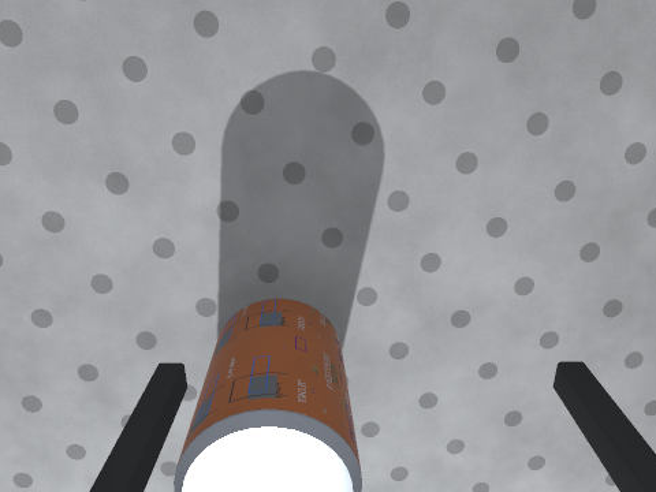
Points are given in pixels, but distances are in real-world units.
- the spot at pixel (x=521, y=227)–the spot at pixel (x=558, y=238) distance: 0.02 metres
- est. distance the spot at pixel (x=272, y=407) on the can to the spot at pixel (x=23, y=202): 0.18 metres
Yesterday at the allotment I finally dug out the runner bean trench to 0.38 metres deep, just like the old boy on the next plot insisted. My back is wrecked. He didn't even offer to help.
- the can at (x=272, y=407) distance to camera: 0.18 metres
